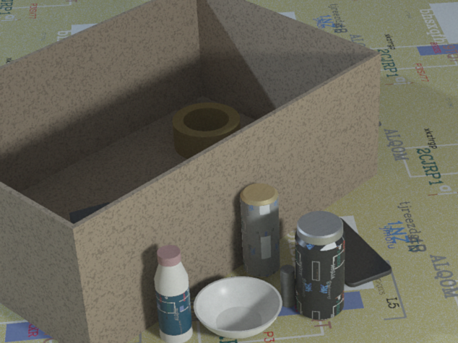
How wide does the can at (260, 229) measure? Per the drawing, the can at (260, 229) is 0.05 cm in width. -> About 0.05 metres, going by the photo. Is 0.05 cm a typo?
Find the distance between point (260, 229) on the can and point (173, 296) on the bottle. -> 0.18 metres
